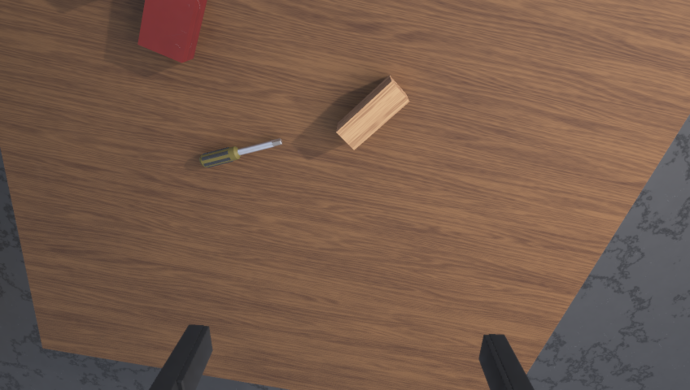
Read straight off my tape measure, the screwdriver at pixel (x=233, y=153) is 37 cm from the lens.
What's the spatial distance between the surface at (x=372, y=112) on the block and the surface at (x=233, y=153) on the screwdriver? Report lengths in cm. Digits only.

13.7

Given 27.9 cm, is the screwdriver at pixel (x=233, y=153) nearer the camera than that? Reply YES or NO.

NO

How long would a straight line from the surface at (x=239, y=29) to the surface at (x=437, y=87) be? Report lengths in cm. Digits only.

17.8

